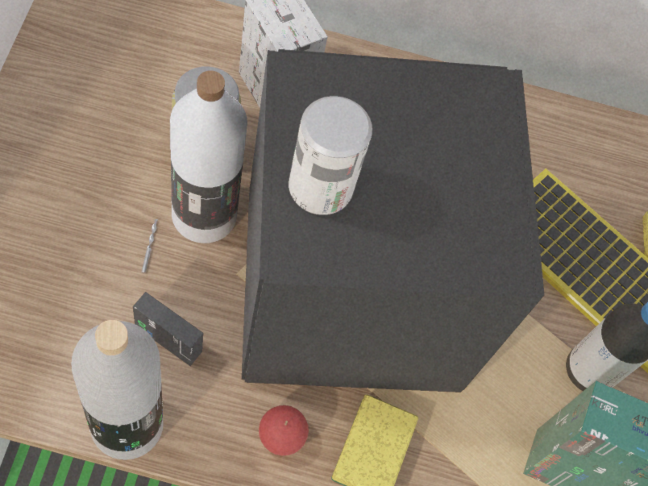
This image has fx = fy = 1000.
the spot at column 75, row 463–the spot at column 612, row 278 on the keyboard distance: 118.6 cm
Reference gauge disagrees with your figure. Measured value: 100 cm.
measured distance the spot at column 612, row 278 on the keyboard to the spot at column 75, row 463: 100 cm
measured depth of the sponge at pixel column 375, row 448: 102.3 cm
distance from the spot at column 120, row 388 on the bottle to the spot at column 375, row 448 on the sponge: 30.8 cm
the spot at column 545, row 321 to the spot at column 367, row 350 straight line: 27.1 cm
